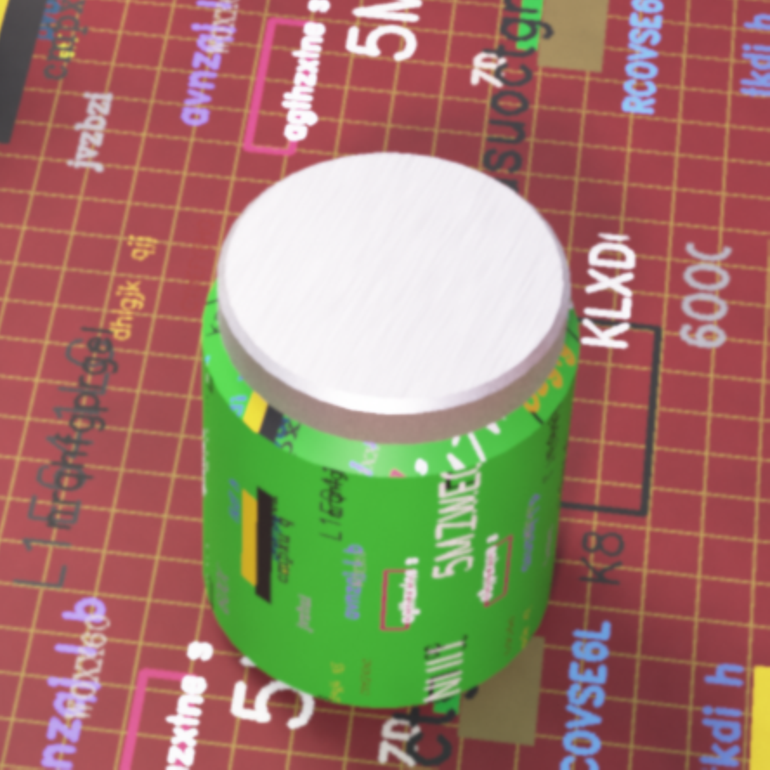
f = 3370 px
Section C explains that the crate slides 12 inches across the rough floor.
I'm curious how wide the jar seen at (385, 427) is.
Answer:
3.3 inches
